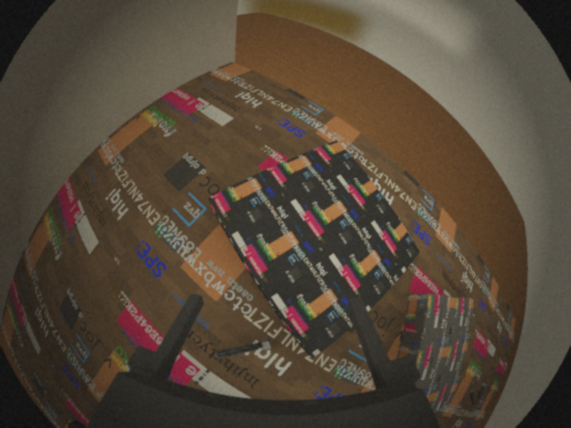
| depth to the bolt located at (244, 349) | 18 cm |
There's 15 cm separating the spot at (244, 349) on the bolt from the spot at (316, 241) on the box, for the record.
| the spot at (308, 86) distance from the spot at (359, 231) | 212 cm |
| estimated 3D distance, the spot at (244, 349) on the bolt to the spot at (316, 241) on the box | 15 cm |
